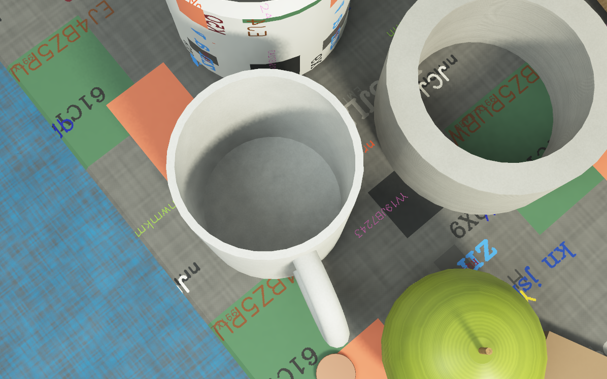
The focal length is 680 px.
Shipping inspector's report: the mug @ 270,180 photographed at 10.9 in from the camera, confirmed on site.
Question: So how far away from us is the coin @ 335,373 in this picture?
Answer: 10.4 in

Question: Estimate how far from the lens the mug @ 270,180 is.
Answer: 10.9 in

